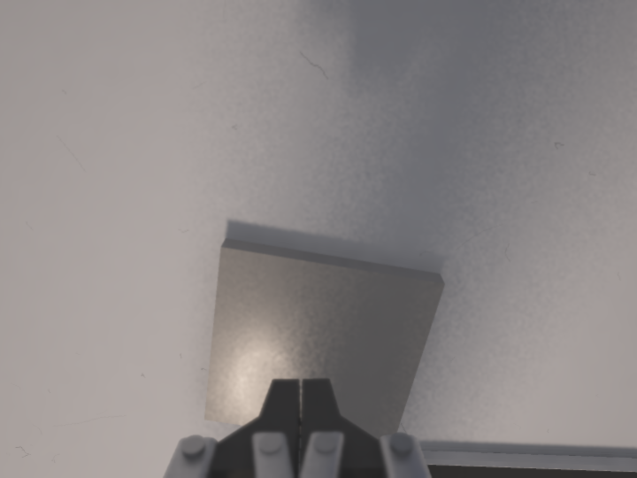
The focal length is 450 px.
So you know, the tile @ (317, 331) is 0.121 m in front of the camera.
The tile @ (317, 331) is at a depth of 0.121 m.
